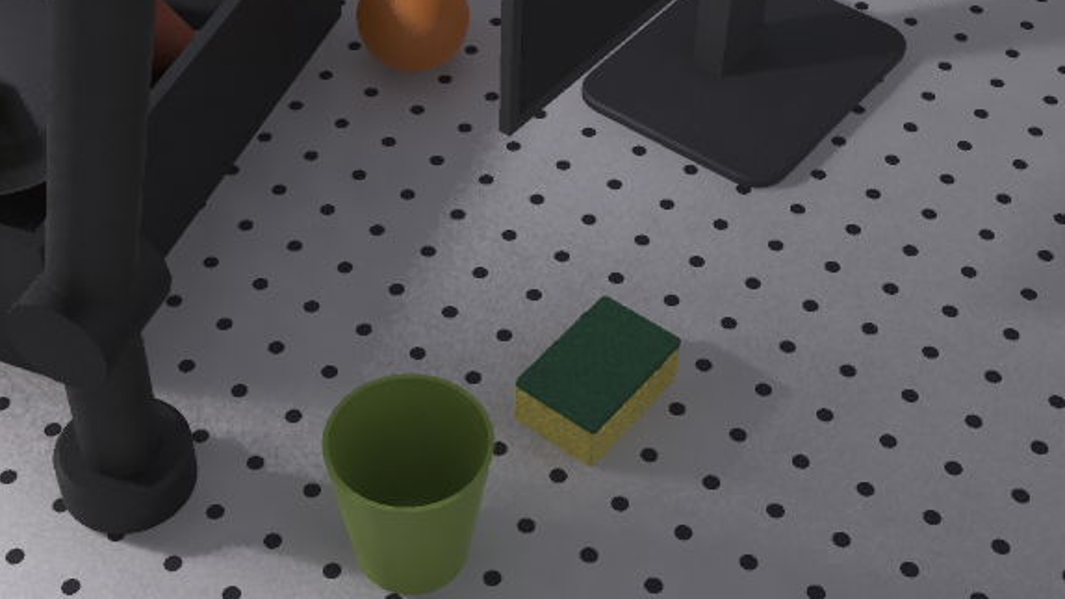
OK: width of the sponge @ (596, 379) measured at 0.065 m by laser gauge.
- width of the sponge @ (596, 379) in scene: 0.065 m
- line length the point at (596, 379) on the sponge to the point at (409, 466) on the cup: 0.124 m
